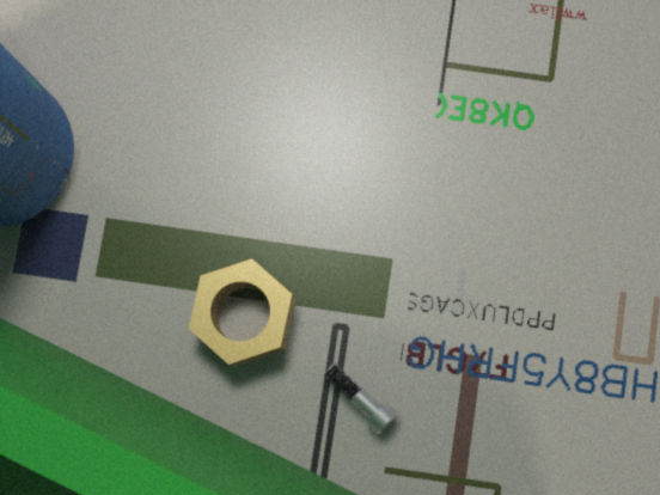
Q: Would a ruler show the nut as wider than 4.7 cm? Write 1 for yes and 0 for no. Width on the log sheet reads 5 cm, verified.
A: 1
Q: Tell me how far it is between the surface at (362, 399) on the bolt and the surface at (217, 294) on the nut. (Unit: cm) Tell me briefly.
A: It comes to 8.2 cm.
